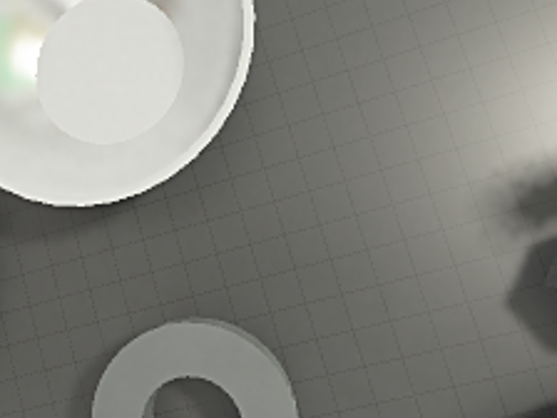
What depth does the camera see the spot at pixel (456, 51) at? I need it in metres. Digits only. 0.211
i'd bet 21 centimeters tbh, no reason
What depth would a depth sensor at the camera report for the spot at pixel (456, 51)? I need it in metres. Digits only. 0.211
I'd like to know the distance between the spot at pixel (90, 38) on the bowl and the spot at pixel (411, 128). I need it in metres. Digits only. 0.116
